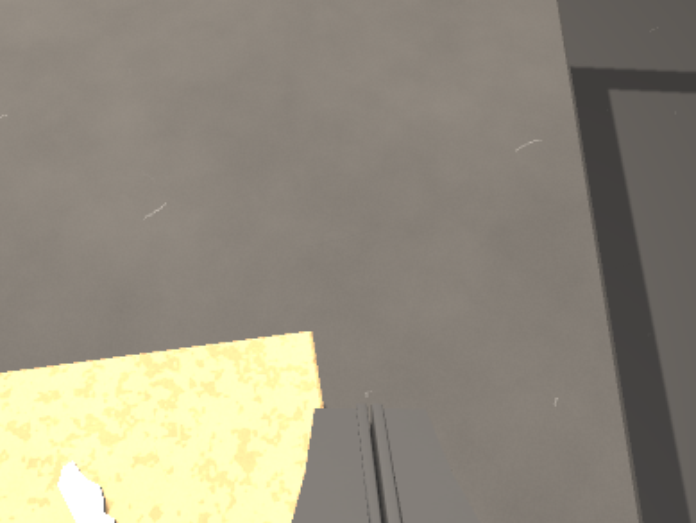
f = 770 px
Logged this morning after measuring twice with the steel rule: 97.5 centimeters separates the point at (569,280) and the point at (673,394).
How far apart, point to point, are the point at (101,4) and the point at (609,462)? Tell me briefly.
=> It comes to 35.5 centimeters.
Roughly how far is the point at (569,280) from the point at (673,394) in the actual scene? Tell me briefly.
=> It comes to 97.5 centimeters.
